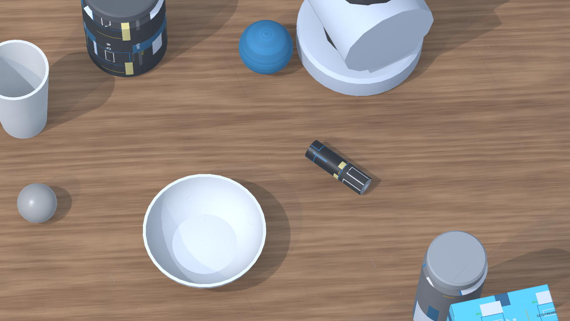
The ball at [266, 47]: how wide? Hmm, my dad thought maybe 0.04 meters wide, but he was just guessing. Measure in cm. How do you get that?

Distance from the camera ≈ 218.2 cm
Edge pixels: (238, 47), (292, 47)
Size in pixels = 292 − 238 = 54 px
Focal length ≈ 2120 px
Real size = distance from the camera × size in pixels / focal length = 218.2 × 54 / 2120 = 5.6 cm
